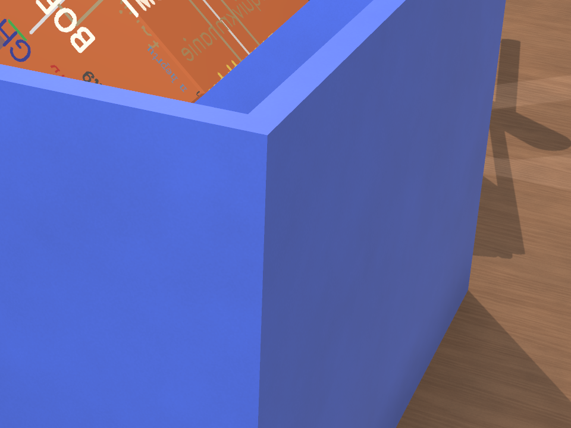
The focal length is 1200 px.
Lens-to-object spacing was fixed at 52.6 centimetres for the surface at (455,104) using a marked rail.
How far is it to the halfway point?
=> That would be 26.3 centimetres.
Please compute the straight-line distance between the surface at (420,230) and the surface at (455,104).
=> It comes to 5.9 centimetres.
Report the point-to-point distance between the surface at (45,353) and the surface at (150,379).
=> It comes to 3.7 centimetres.
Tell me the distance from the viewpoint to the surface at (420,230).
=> Depth: 51.3 centimetres.
